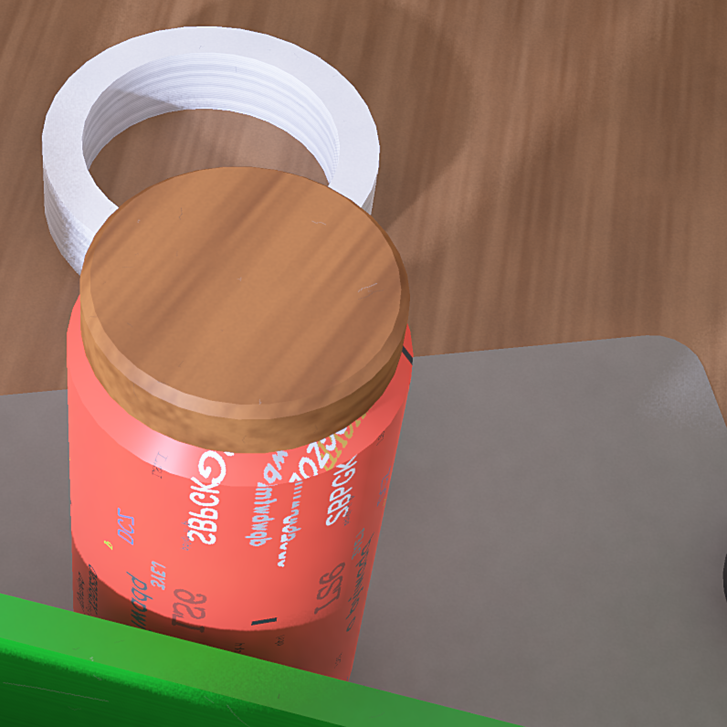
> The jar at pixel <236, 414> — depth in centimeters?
36.5 cm or so.
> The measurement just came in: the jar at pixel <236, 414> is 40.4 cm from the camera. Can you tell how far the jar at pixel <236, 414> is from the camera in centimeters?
40.4 cm, as you mentioned.
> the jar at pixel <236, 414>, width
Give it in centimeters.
7.6 cm
